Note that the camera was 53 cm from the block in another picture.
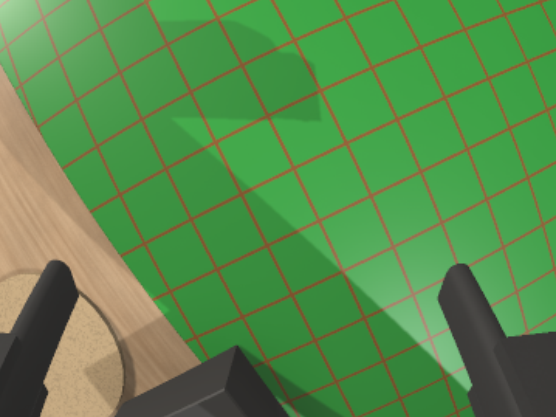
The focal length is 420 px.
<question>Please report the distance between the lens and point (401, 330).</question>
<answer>20 cm</answer>
